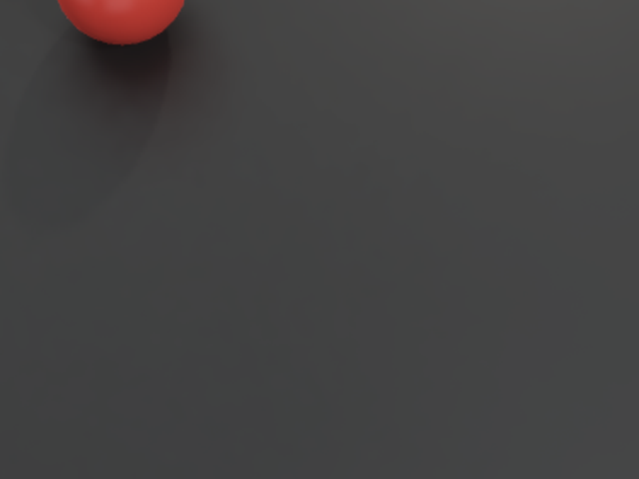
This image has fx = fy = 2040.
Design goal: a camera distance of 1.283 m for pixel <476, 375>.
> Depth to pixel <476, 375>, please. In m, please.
1.071 m
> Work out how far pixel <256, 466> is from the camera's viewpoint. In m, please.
1.051 m
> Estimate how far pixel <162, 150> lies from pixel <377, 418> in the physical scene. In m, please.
0.208 m
